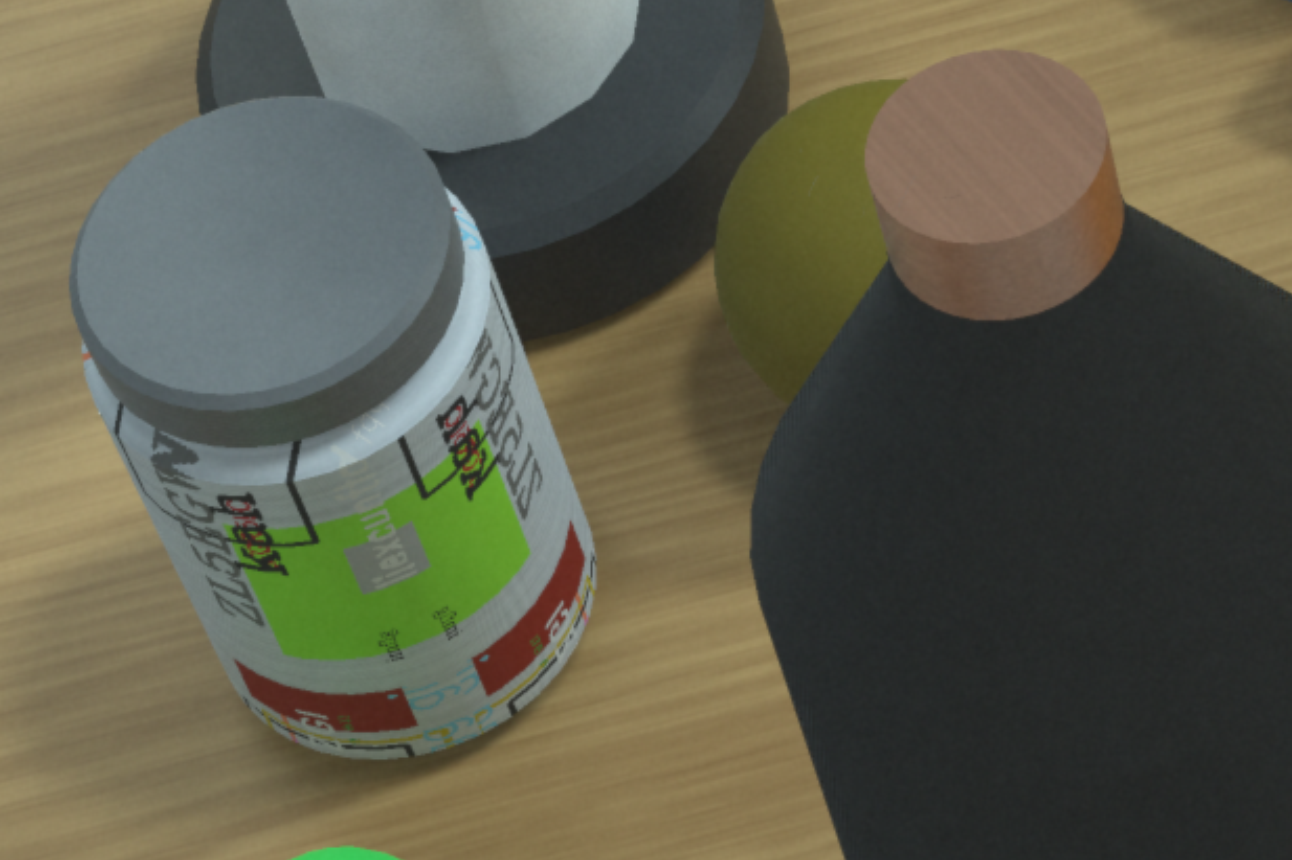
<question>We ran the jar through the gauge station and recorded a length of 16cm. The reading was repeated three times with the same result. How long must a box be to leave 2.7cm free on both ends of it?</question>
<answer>21.4cm.</answer>
